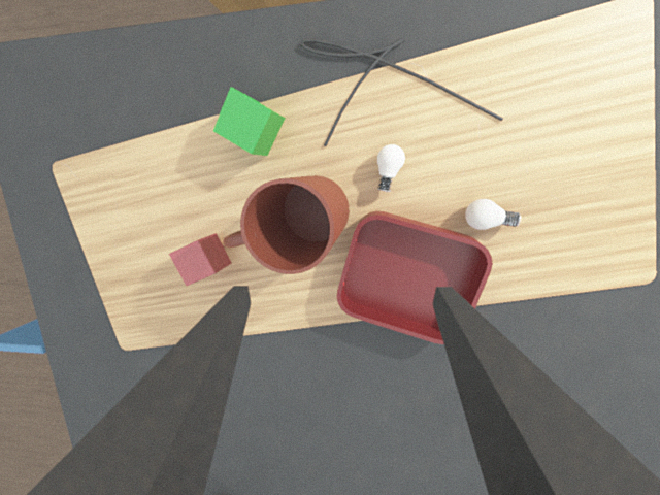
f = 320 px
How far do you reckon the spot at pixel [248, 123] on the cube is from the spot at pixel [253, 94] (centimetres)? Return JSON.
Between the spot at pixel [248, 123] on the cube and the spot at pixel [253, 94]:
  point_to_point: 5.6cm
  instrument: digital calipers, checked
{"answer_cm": 5.6}
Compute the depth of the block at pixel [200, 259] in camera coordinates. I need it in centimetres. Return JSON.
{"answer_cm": 32.4}
